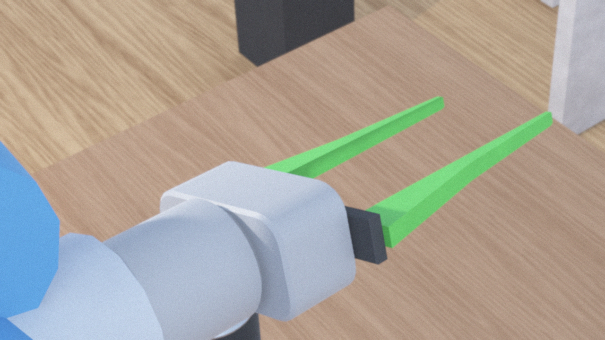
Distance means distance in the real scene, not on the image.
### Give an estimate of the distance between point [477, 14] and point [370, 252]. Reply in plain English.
202.4 centimeters or so.

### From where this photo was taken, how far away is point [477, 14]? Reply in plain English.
Its depth is about 244.9 centimeters.

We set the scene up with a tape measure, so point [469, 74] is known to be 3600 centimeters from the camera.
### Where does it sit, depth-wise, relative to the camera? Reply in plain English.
Roughly 101.4 centimeters. The 3600 centimeters figure must have the wrong number or unit.

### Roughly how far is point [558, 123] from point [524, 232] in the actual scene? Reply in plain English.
~11.9 centimeters

